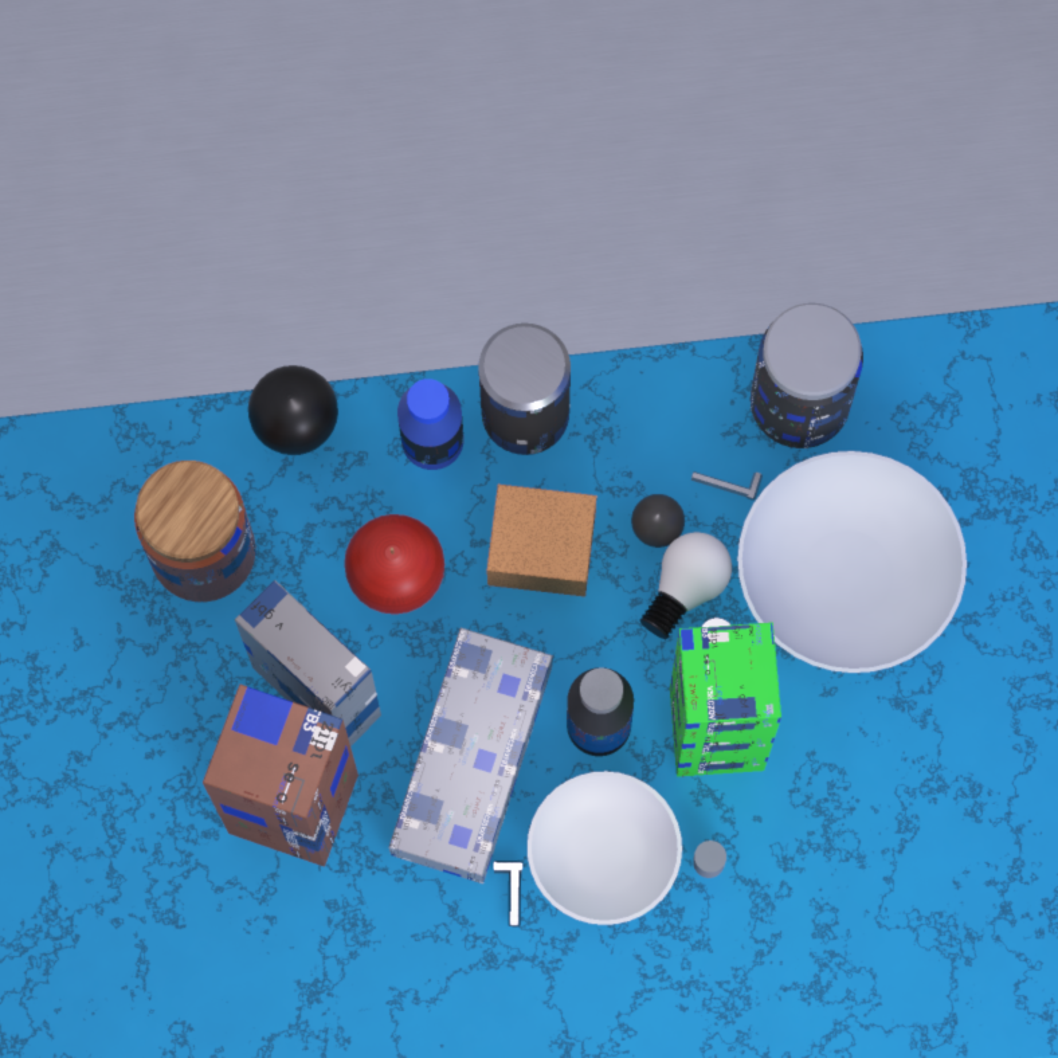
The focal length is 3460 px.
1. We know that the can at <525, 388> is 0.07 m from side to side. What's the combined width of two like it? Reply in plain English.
That would be 0.14 m.
